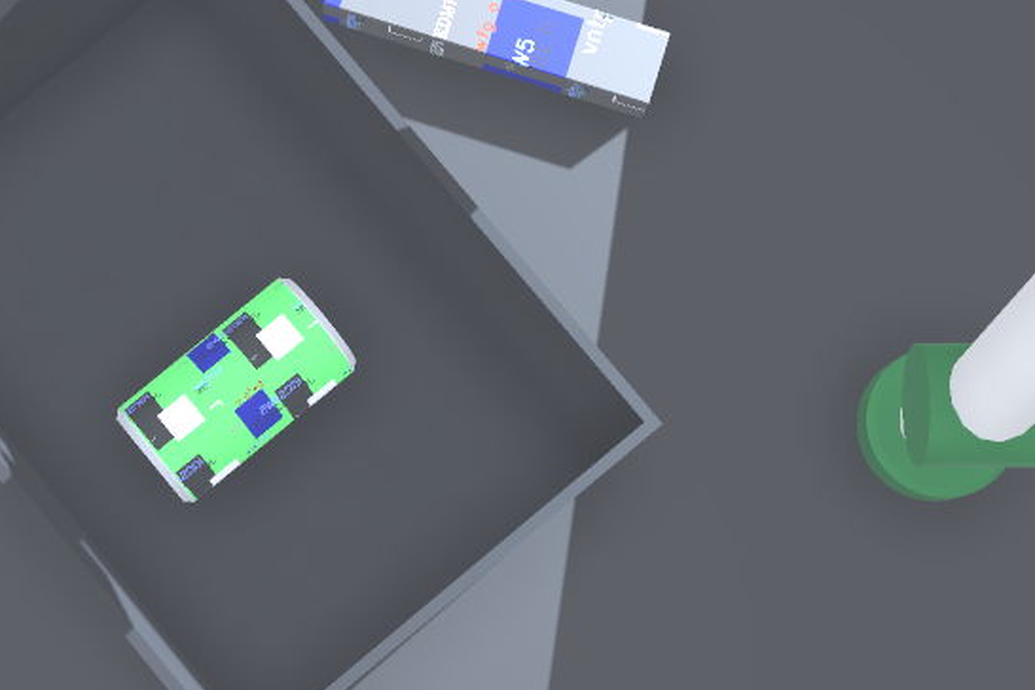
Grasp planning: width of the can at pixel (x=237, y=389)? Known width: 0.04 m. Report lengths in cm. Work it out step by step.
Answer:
Actual size = 4.0 cm (from the question)
Answer: 4.0 cm
